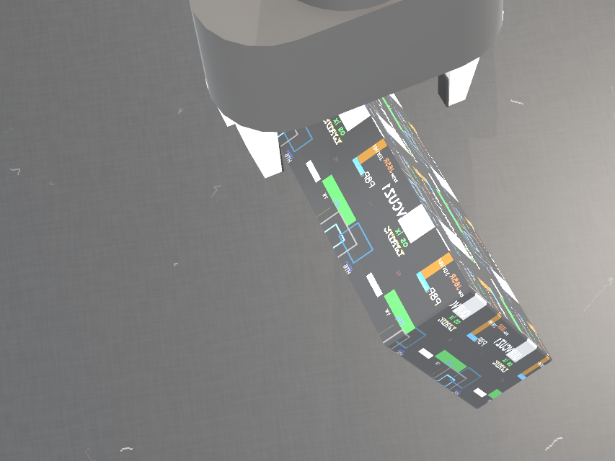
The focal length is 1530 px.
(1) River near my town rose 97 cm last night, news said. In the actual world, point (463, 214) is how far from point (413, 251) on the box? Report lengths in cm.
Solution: 9.6
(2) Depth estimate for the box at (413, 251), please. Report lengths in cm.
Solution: 54.1
